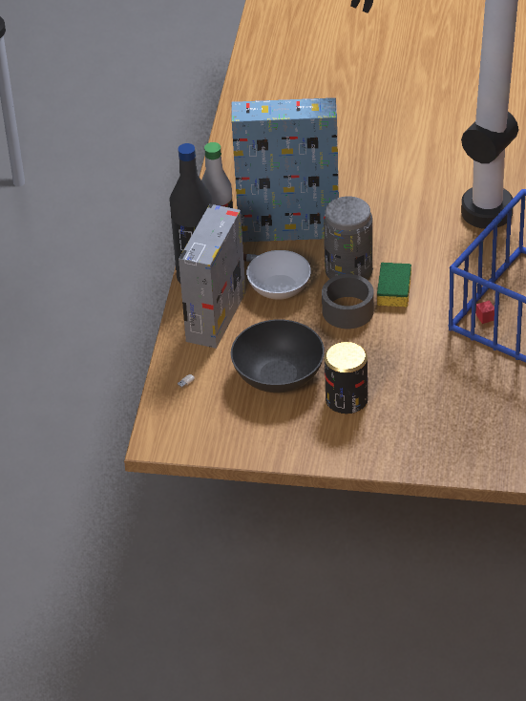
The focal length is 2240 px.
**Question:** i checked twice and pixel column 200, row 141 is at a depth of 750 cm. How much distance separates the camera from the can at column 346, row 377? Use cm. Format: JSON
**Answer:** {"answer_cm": 529}

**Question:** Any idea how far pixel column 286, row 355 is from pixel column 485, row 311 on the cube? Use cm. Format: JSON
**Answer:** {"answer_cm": 51}

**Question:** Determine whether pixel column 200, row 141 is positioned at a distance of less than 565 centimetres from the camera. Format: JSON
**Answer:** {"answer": false}

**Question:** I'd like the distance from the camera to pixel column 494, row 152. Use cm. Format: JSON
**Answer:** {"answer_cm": 566}

